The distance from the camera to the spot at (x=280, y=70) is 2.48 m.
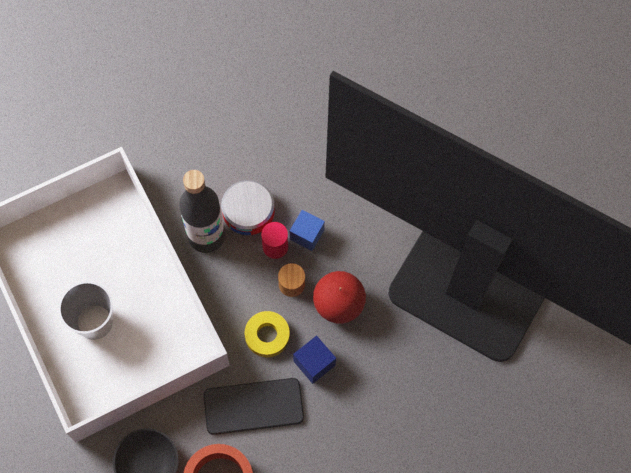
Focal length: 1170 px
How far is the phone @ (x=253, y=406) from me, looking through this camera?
2.22 m

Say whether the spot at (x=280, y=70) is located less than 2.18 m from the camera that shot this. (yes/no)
no

